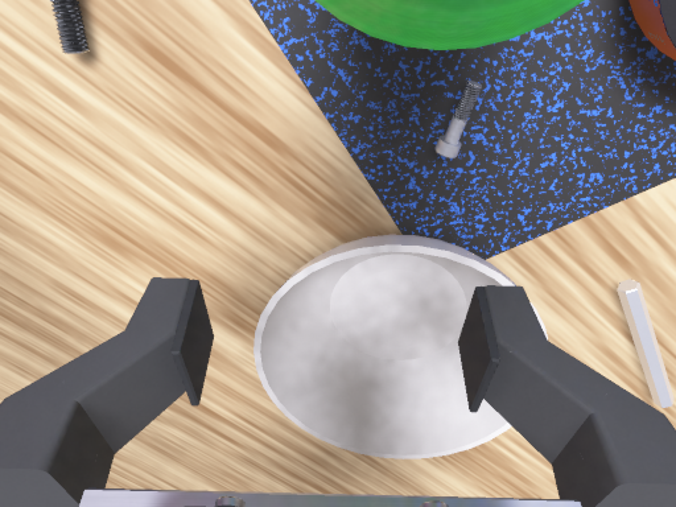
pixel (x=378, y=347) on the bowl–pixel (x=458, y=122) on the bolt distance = 12.5 cm
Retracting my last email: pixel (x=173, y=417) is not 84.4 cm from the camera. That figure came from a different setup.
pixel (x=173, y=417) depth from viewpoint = 32.9 cm
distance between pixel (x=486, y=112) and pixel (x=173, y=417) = 25.8 cm
